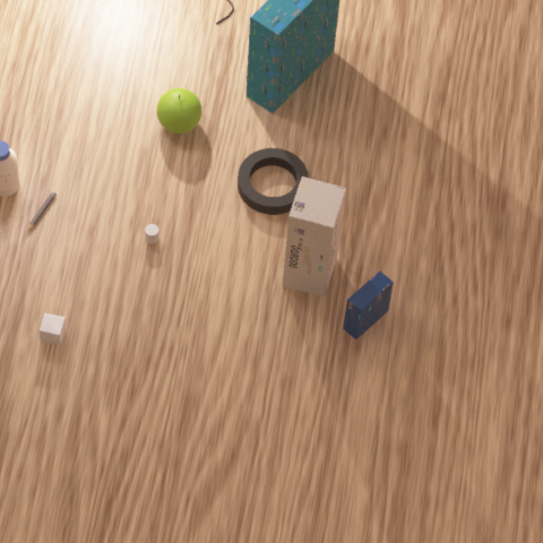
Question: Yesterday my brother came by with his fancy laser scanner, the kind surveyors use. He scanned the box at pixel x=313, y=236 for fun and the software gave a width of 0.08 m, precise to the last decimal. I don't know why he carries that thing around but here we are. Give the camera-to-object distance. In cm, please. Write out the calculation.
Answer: Physical size = 8.0 cm (your figure)
Endpoints: (287, 233), (338, 240)
Apparent size = sqrt((338 - 287)^2 + (240 - 233)^2) = 51 px
Focal length ≈ 2030 px
Depth = focal length * physical size / apparent size = 2030 * 8.0 / 51 = 318.4 cm
